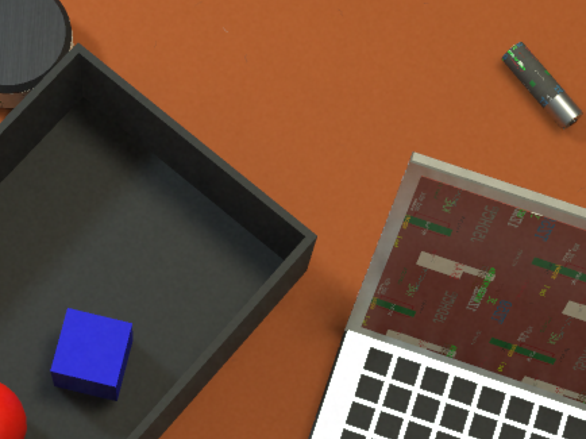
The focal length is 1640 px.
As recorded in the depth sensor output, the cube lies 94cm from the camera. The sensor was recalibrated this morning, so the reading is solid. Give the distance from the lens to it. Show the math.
Distance = 94.0 cm (from the question)
Answer: 94.0 cm
